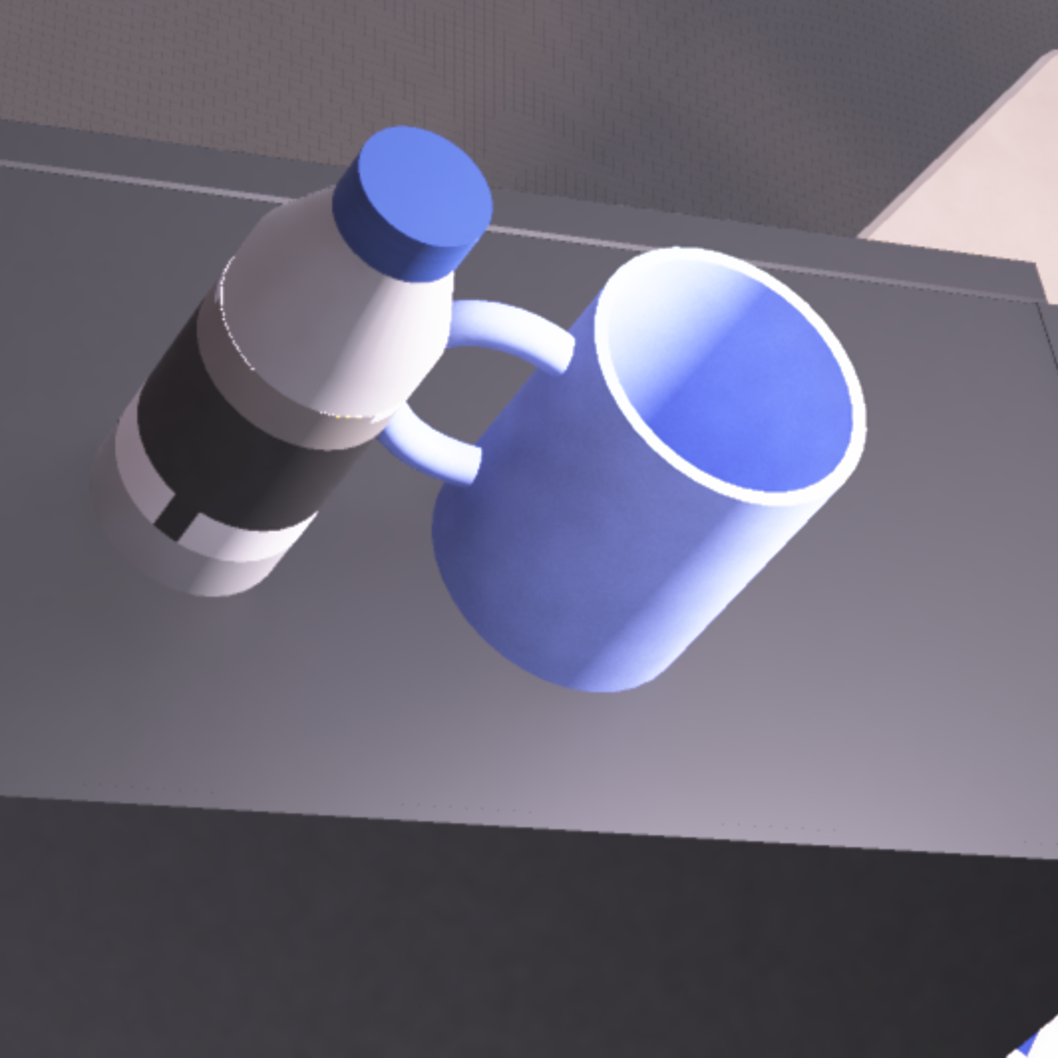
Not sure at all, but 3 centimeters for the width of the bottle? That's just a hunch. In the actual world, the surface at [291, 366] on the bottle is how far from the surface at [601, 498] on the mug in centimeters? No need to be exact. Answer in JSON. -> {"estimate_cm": 9}
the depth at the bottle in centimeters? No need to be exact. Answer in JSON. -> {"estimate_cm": 85}
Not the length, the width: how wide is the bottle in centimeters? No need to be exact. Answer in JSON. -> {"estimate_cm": 5}
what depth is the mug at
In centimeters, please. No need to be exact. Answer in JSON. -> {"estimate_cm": 90}
